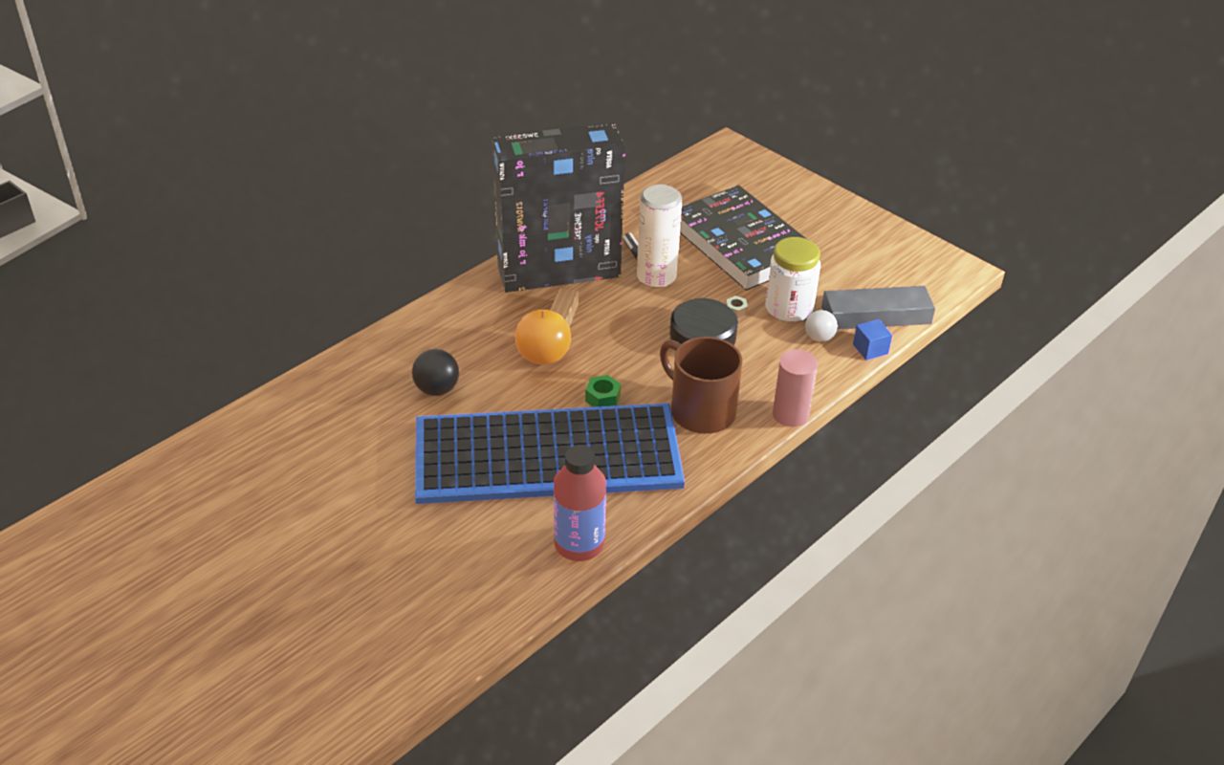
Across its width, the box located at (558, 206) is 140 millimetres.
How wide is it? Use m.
0.14
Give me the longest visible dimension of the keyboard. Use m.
0.26
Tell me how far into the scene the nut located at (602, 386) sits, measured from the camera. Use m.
1.39
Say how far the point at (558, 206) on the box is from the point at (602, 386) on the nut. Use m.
0.21
